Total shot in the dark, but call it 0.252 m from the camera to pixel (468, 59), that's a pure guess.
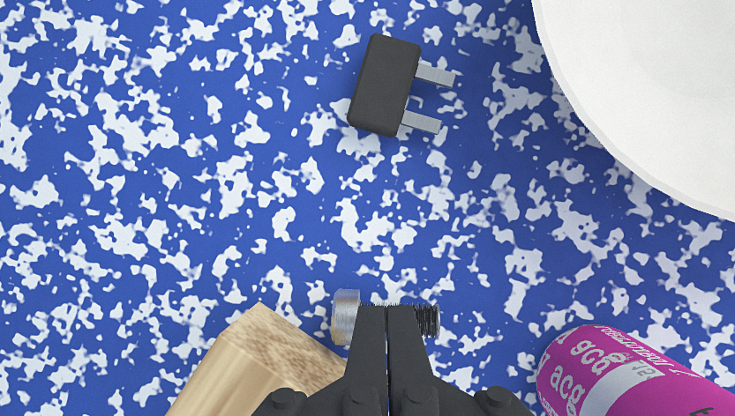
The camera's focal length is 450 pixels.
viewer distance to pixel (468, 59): 0.21 m
